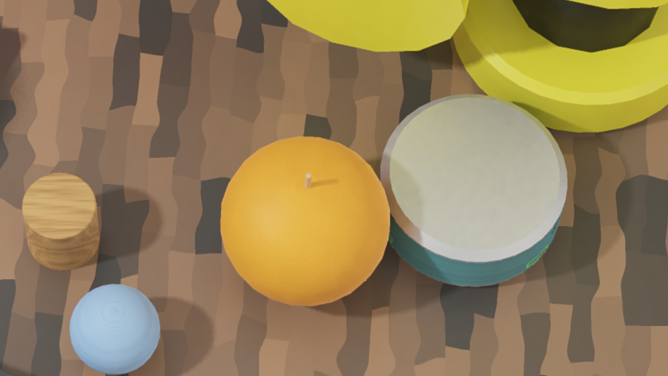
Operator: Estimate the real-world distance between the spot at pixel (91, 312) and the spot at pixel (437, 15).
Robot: 20 cm
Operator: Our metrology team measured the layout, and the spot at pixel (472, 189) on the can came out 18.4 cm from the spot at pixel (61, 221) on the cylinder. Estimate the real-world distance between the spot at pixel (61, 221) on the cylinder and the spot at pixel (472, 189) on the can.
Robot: 18.4 cm
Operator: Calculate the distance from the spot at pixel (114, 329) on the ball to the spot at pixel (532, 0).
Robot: 24.4 cm
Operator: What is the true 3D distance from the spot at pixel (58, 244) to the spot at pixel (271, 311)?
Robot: 10.1 cm
